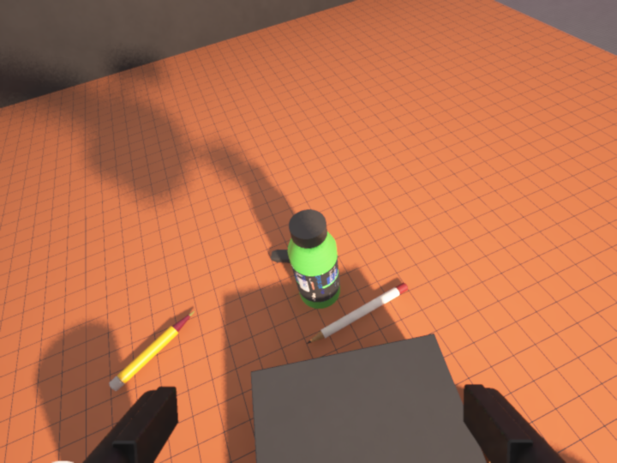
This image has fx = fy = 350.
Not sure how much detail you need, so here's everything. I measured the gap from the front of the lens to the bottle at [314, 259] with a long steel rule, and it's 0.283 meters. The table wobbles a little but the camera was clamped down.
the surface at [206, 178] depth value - 0.487 meters
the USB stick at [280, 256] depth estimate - 0.382 meters
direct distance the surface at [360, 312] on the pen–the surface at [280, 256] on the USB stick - 0.106 meters
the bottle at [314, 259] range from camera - 0.283 meters
